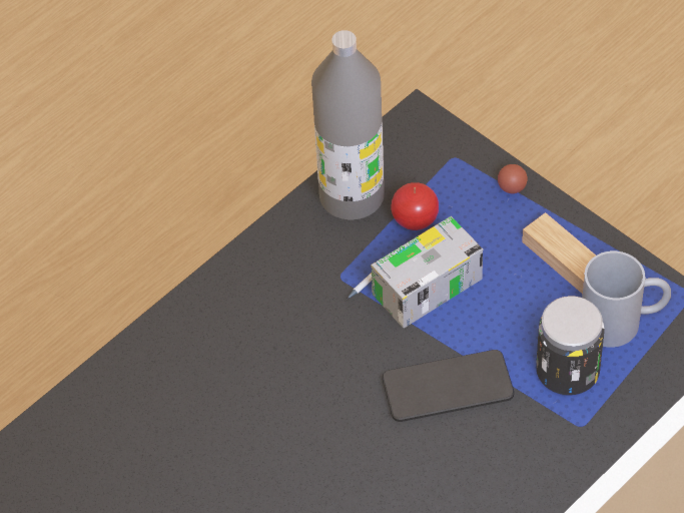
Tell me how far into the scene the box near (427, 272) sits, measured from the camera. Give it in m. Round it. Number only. 2.8
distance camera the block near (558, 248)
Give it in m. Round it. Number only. 2.9
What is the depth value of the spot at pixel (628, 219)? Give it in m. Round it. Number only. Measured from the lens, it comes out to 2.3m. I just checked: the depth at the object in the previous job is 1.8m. 2.3
